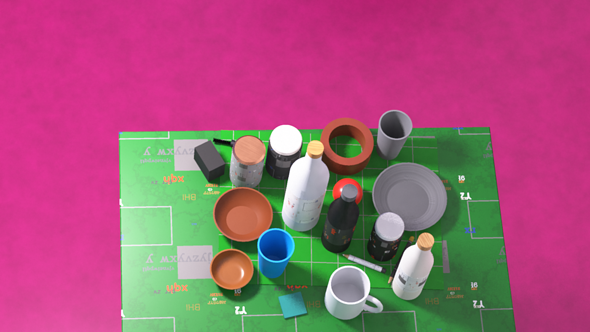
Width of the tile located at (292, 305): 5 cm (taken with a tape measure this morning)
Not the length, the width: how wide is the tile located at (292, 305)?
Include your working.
Physical size = 5.0 cm, as given
So the width is 5.0 cm.
